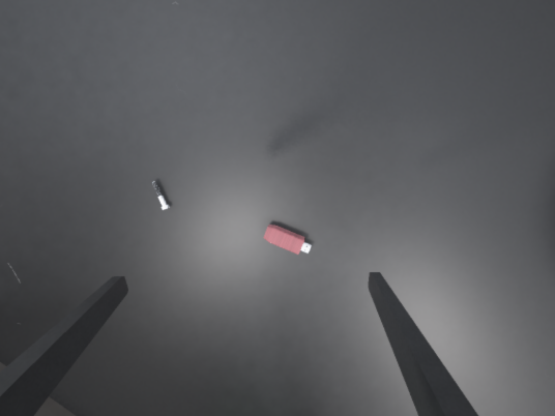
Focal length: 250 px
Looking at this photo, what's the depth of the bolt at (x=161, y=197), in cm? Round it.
Approximately 22 centimeters.
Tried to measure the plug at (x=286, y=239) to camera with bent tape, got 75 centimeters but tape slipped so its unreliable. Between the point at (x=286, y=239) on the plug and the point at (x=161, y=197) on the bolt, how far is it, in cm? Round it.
Approximately 11 centimeters.
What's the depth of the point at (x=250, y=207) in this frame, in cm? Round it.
Approximately 21 centimeters.
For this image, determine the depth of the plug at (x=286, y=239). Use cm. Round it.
Approximately 20 centimeters.
